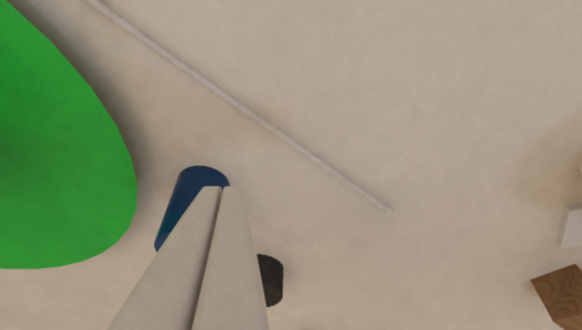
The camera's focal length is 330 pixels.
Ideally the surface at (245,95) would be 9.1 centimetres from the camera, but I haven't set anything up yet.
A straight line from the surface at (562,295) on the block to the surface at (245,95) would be 29.3 centimetres long.
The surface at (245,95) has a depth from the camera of 16.8 centimetres.
